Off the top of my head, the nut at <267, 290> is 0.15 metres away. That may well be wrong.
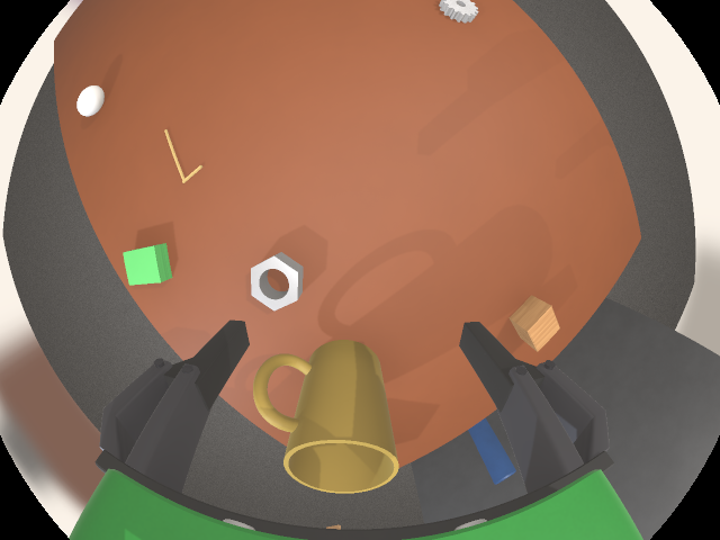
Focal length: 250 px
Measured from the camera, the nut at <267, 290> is 0.191 metres away.
